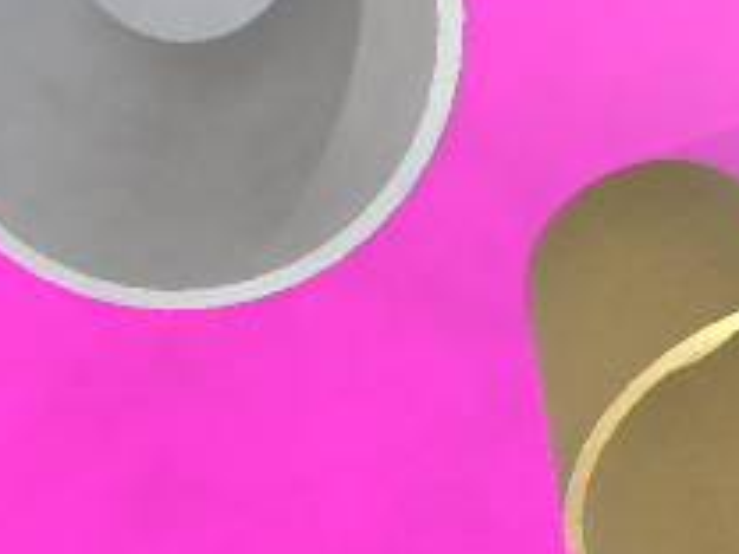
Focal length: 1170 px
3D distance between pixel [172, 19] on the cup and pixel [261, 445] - 107 millimeters
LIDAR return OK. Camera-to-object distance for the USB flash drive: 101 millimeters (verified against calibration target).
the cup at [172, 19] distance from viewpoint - 232 millimeters
